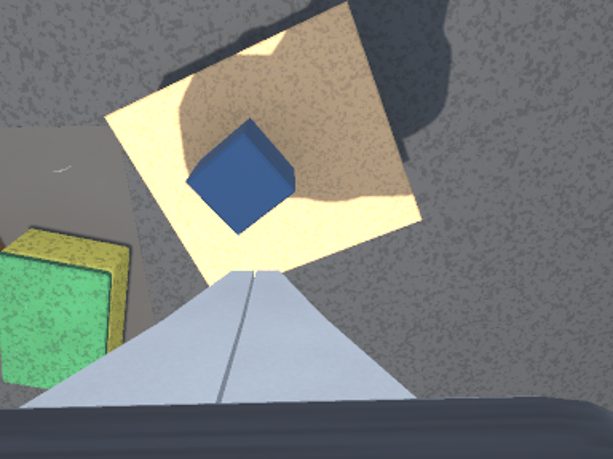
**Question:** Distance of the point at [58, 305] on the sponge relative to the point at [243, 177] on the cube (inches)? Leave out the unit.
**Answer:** 7.3

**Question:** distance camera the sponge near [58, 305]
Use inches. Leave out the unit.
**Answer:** 10.1

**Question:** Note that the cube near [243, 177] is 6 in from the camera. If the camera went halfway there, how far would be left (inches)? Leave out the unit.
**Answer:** 3

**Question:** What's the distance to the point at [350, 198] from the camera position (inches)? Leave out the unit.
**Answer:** 7.5

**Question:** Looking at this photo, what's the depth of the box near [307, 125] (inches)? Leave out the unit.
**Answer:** 6.9

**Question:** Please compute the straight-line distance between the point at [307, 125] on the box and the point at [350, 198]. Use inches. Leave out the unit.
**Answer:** 1.6

